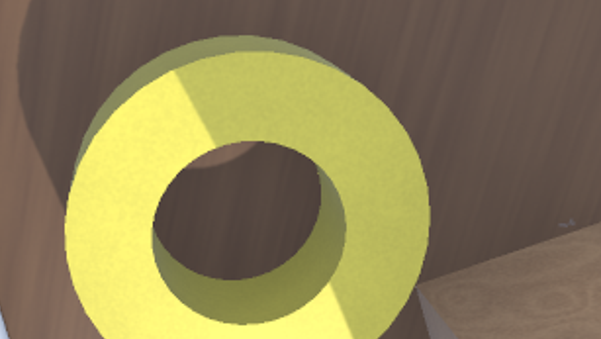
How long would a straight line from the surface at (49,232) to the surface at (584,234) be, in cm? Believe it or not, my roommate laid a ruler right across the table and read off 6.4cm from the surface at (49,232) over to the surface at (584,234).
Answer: I'll go with the given 6.4cm.
